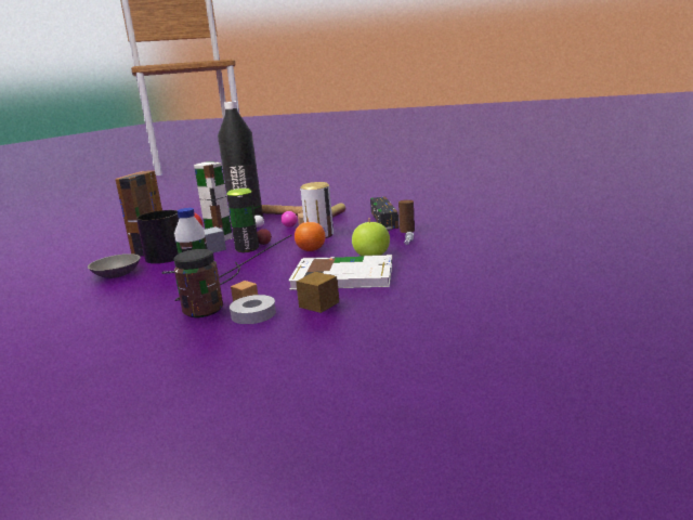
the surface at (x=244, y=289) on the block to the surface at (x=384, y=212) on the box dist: 48.1 cm
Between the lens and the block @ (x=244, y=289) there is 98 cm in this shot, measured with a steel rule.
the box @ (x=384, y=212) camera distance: 138.3 cm
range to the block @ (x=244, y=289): 98 cm
